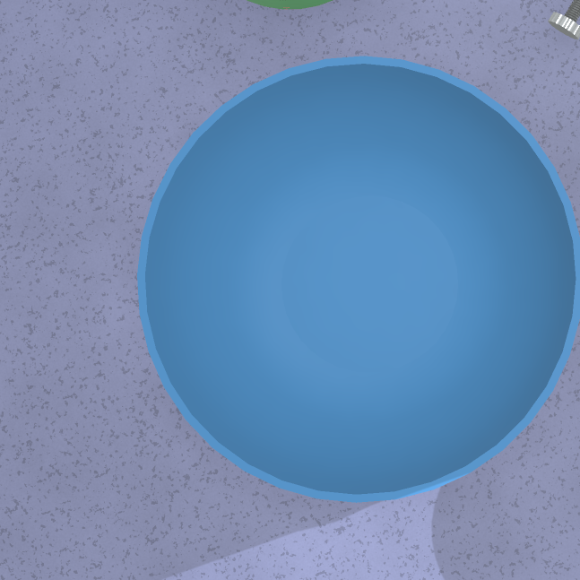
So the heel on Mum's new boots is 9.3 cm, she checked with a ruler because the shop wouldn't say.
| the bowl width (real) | 16.8 cm |
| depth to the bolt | 85.8 cm |
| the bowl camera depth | 85.3 cm |
